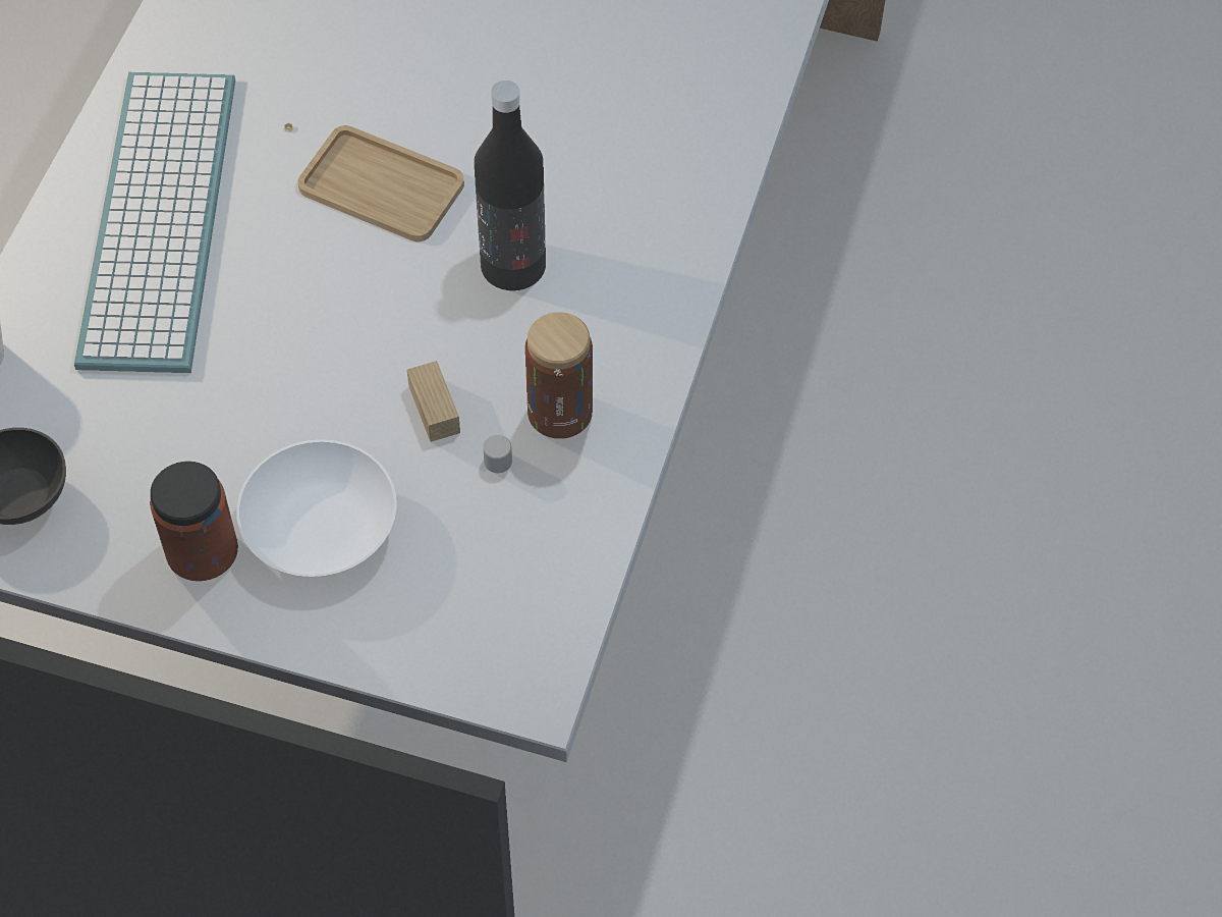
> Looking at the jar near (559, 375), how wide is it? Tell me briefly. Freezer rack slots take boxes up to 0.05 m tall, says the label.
0.07 m
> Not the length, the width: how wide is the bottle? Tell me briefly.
The bottle: about 0.07 m.
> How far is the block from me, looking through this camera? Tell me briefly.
I'd say 2.51 m.
